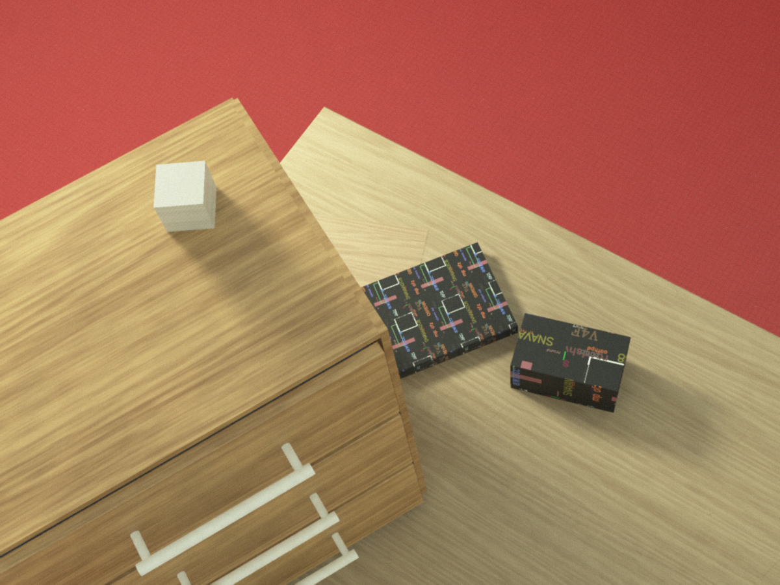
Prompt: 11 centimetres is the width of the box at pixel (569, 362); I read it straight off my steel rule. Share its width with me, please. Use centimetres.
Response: 11 centimeters

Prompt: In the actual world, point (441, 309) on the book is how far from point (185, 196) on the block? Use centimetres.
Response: about 46.9 centimeters

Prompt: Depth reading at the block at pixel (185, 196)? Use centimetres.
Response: about 87.2 centimeters

